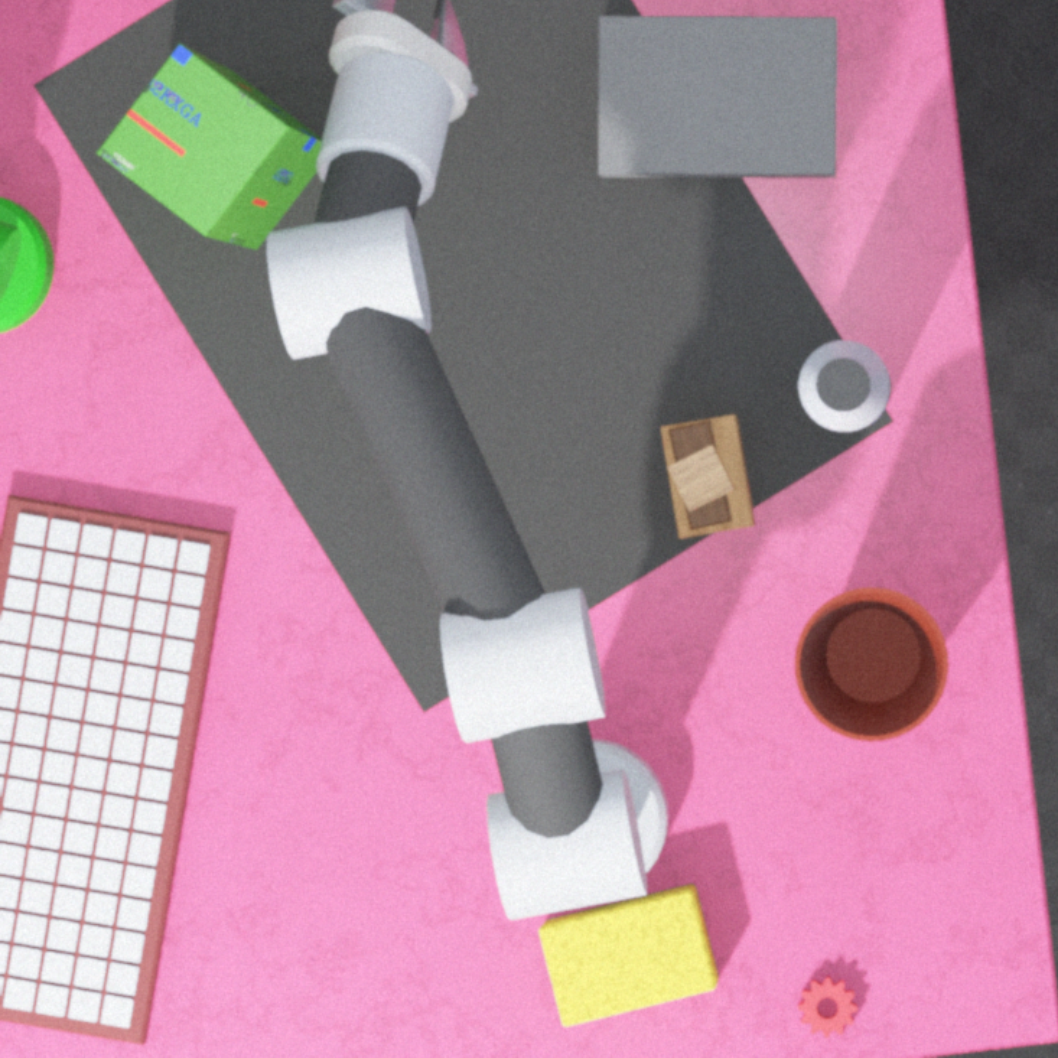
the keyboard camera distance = 9 ft
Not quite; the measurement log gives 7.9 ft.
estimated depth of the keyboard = 7.9 ft
